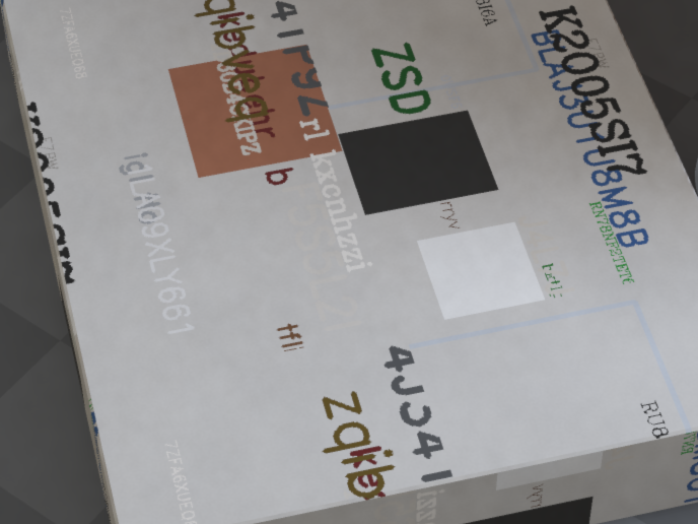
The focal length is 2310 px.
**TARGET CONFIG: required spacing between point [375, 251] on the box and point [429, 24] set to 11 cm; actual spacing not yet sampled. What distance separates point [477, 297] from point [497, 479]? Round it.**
roughly 6 cm

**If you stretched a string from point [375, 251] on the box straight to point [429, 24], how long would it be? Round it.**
roughly 9 cm

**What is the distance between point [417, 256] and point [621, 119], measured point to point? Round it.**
roughly 8 cm

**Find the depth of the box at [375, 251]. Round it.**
roughly 65 cm

